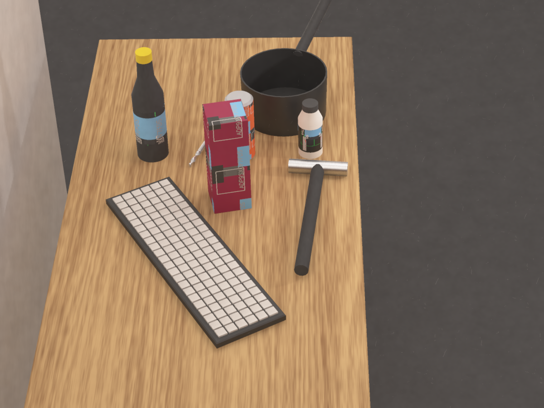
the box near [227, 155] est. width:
0.08 m
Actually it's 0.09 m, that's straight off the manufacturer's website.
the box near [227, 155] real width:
0.09 m
